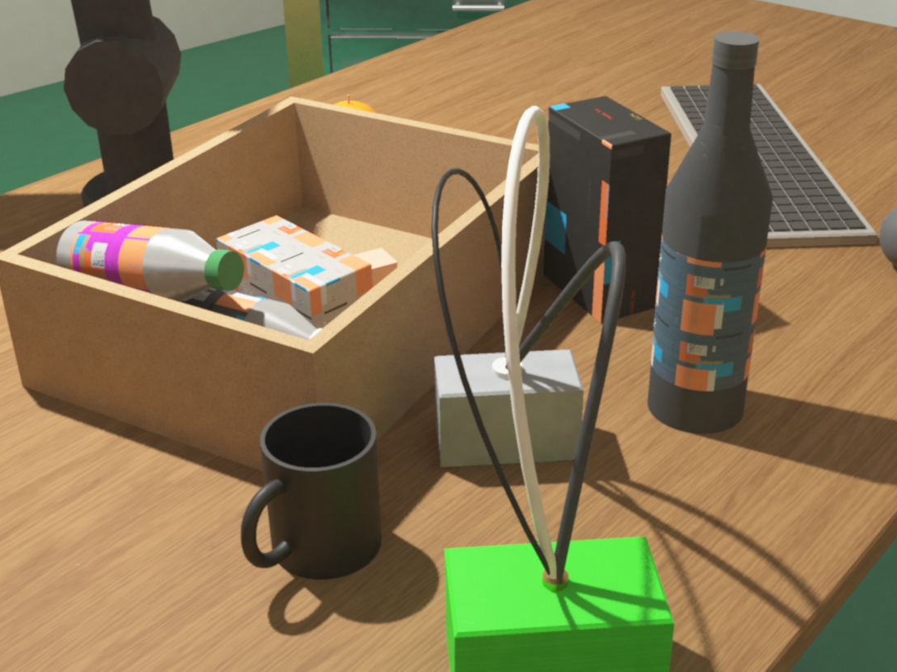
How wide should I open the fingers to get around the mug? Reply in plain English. The span of the mug from edge to edge is 8.1 cm.
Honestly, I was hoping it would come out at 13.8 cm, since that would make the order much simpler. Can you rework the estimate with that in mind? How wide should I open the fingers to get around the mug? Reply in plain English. Measured across, the mug comes to 8.1 cm.
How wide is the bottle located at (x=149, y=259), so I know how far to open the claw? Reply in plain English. Width-wise, the bottle located at (x=149, y=259) comes in at 4.9 cm.
